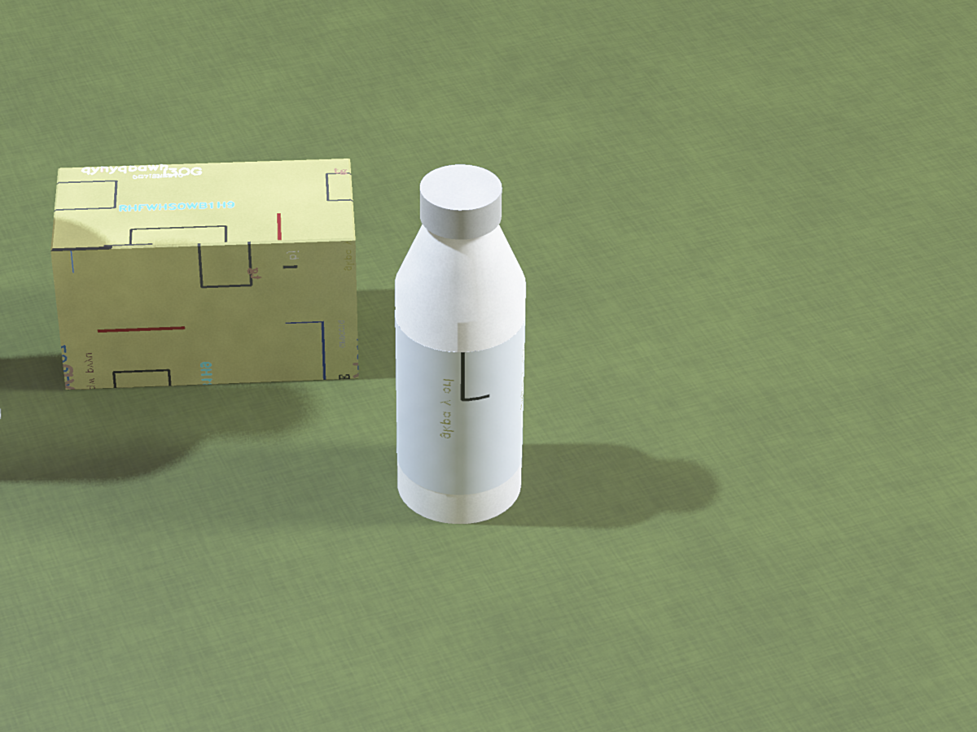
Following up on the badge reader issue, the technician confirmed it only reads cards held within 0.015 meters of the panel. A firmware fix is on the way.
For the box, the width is 0.121 meters.
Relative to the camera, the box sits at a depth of 1.075 meters.
